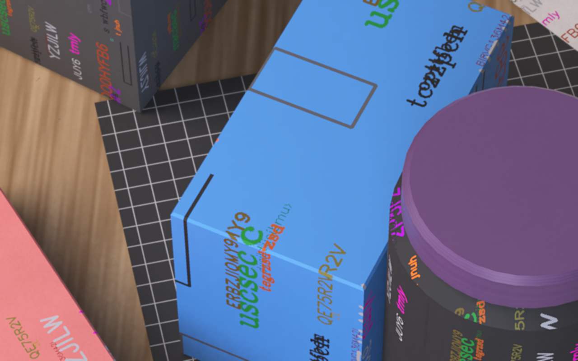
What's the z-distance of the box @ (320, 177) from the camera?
29.2 inches
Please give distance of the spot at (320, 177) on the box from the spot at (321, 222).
0.7 inches
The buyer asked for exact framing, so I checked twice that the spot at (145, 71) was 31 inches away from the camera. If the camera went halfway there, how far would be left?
15.5 inches
